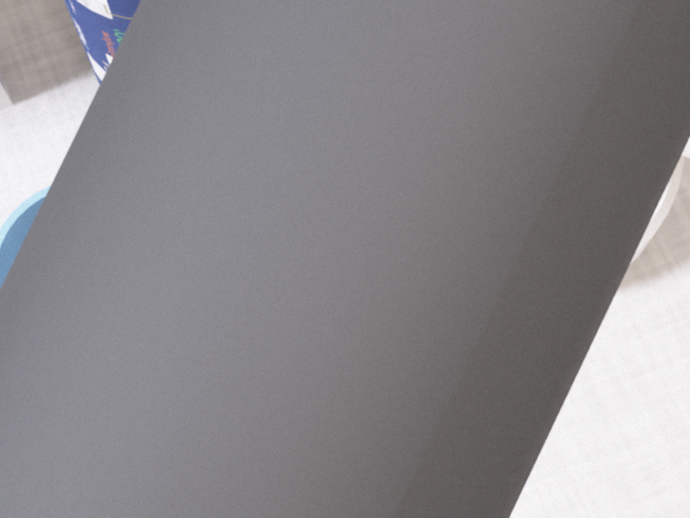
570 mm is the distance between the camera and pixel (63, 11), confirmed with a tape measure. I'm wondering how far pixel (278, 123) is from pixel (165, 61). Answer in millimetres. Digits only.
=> 19
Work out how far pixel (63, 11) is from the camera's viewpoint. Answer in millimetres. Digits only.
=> 570
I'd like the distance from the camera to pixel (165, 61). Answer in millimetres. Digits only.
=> 152
